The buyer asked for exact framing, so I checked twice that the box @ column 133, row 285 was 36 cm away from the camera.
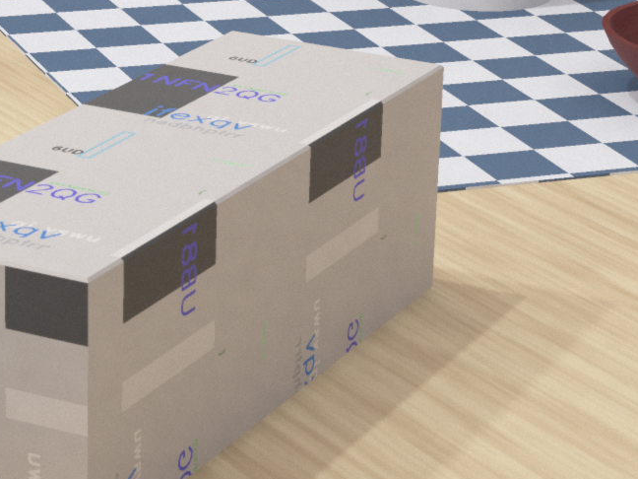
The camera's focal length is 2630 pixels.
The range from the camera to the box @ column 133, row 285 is 36 cm.
